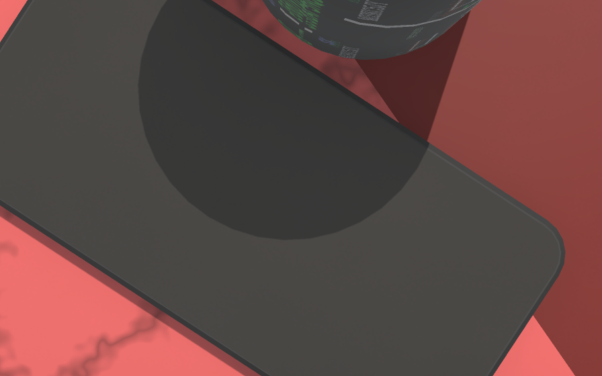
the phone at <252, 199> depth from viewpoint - 326 mm
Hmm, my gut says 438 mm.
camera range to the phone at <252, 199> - 326 mm
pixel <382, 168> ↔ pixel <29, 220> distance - 95 mm
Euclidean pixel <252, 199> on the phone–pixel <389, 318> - 48 mm
